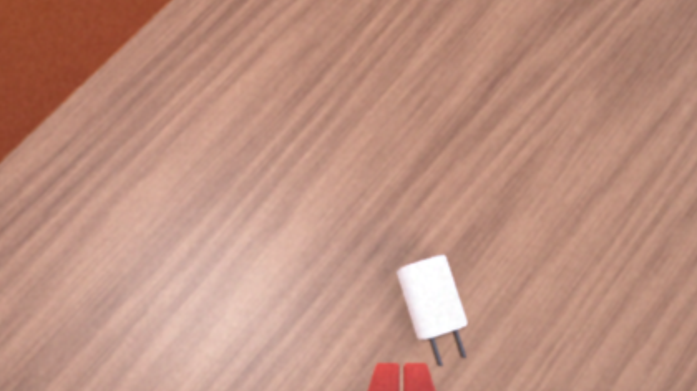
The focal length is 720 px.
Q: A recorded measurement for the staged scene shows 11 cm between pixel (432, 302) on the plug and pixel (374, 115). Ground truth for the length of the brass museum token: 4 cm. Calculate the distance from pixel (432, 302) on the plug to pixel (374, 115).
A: Pixel (432, 302) on the plug and pixel (374, 115) are 11 cm apart.
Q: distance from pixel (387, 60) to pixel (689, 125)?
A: From pixel (387, 60) to pixel (689, 125) it is 19 cm.
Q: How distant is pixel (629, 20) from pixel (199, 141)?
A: Measured in 3D, the distance from pixel (199, 141) to pixel (629, 20) is 27 cm.
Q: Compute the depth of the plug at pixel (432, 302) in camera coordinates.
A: The z-distance from the camera to the plug at pixel (432, 302) is 36 cm.
